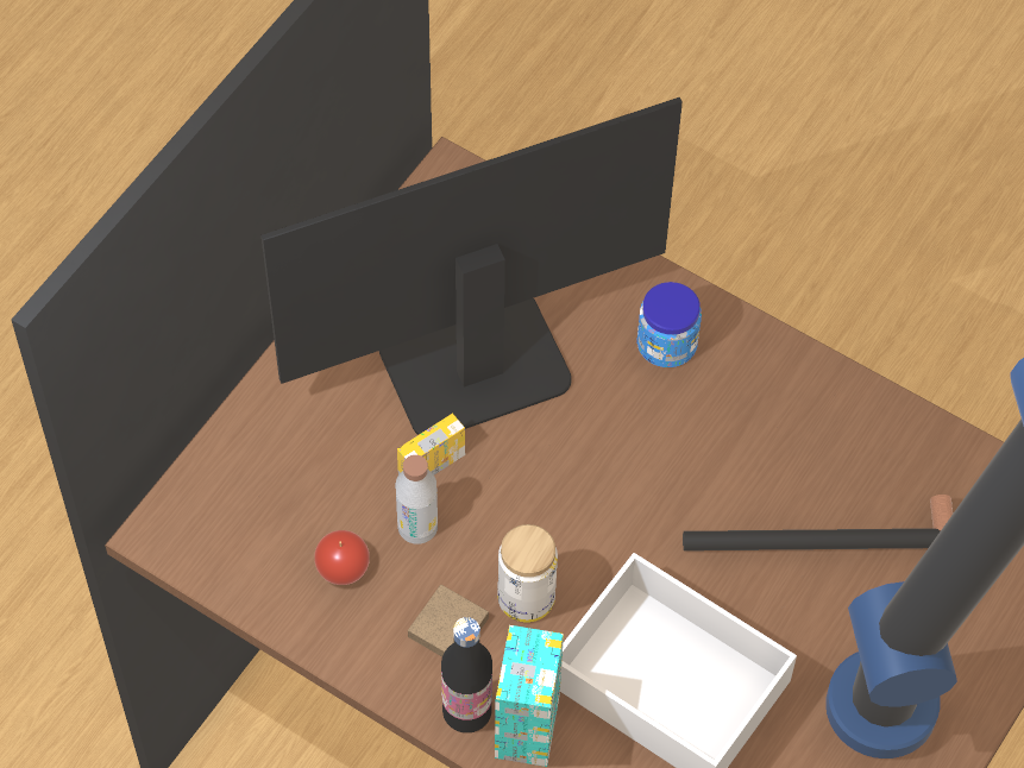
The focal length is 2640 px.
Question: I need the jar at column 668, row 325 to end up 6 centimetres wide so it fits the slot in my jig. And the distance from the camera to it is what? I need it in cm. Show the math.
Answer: Actual size ≈ 7.8 cm
Edge pixels: (638, 320), (699, 328)
Size in pixels = √((699 − 638)² + (328 − 320)²) = 62 px
Depth = focal length × actual size ÷ size in pixels = 2640 × 7.8 ÷ 62 = 332.1 cm
